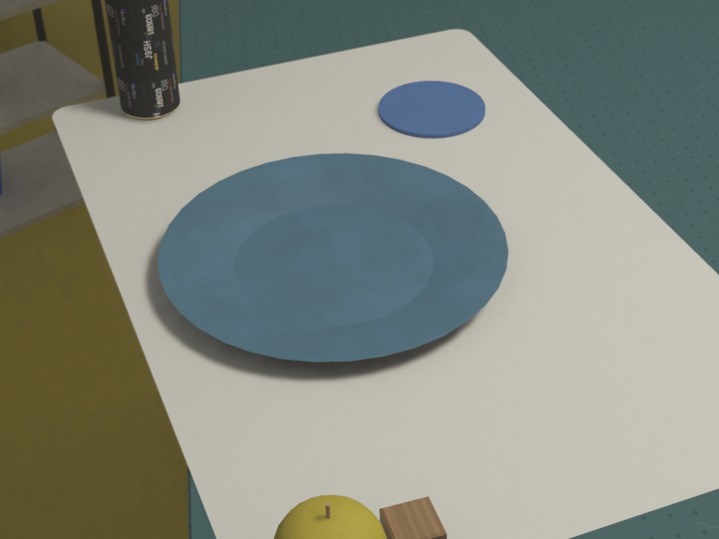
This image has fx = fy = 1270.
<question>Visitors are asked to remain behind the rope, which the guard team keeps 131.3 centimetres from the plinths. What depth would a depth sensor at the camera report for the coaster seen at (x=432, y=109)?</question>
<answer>112.1 centimetres.</answer>
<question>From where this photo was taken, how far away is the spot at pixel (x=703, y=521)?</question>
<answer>74.4 centimetres.</answer>
